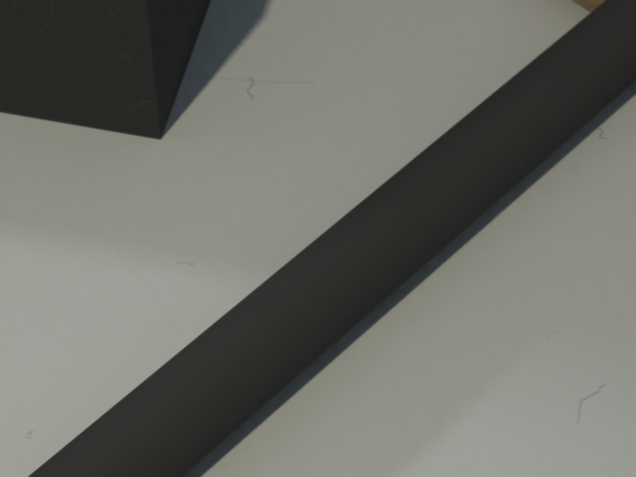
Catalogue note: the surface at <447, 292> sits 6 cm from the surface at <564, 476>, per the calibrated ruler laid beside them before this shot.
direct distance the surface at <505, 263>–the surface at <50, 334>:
12 cm.
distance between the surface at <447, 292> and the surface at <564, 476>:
6 cm.
